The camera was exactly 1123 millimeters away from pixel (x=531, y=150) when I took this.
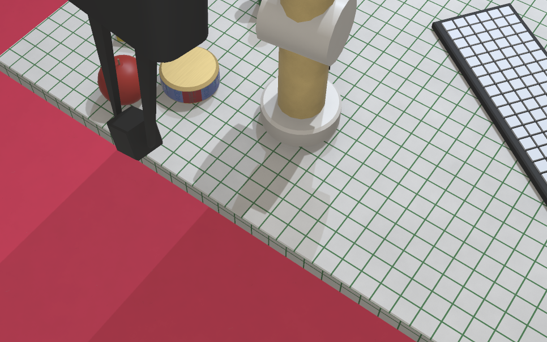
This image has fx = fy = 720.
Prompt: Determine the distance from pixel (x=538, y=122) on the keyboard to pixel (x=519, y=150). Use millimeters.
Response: about 66 millimeters

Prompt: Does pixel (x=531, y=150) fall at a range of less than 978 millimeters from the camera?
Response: no

